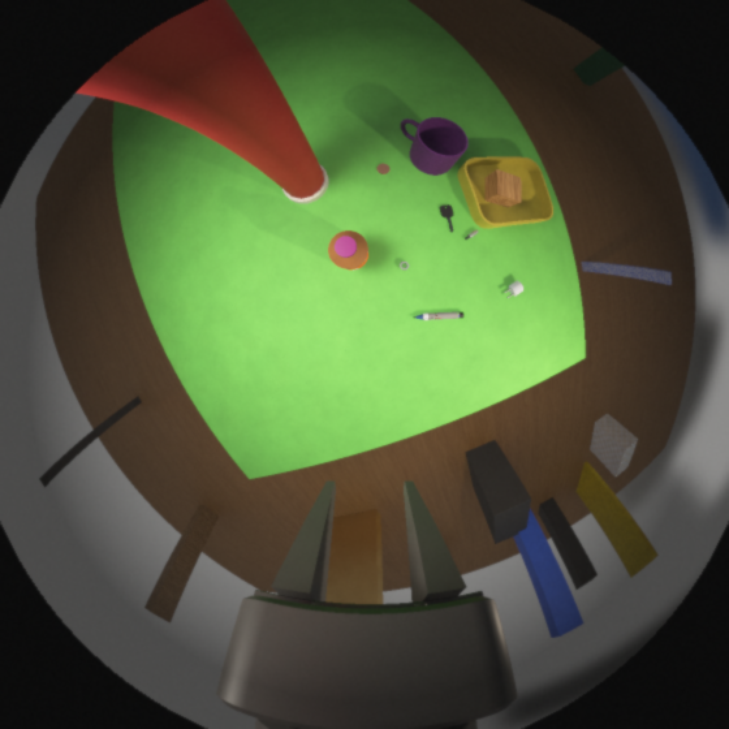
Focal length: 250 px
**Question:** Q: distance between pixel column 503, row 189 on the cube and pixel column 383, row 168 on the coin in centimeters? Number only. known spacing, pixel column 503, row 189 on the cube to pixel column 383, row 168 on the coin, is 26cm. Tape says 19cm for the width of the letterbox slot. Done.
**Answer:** 26

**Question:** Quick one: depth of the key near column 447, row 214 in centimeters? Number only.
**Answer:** 44.8

